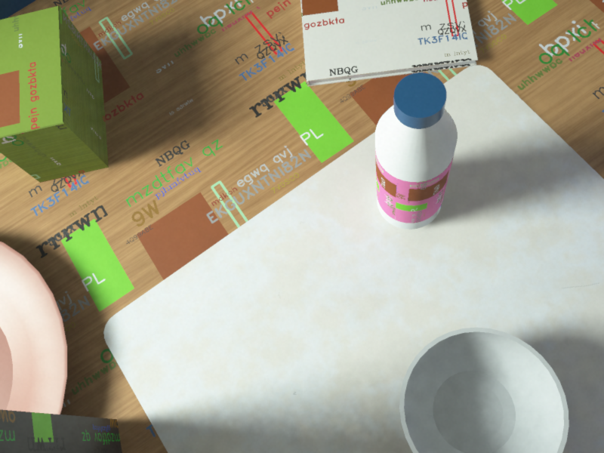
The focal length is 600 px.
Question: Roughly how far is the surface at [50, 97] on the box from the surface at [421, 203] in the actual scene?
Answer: Roughly 0.301 m

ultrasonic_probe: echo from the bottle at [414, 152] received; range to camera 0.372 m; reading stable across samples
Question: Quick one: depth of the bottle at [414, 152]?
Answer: 0.372 m

